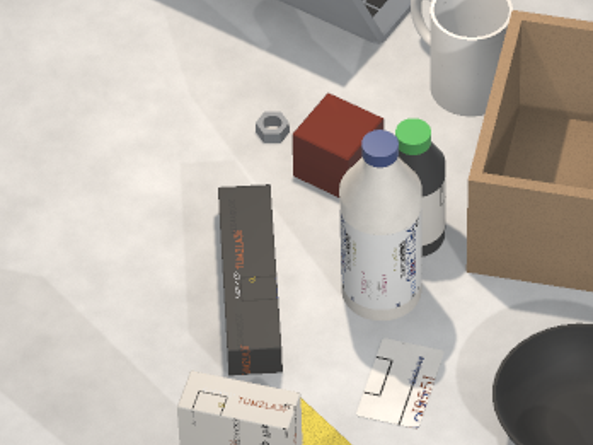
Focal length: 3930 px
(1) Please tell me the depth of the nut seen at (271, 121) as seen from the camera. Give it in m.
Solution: 3.48 metres
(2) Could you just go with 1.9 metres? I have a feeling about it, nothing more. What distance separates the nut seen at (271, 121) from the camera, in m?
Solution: 3.48 metres
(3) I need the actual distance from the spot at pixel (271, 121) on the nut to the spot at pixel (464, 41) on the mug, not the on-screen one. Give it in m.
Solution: 0.19 metres
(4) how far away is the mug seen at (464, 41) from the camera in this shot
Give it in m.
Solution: 3.41 metres
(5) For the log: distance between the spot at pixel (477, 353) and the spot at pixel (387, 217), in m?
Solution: 0.16 metres
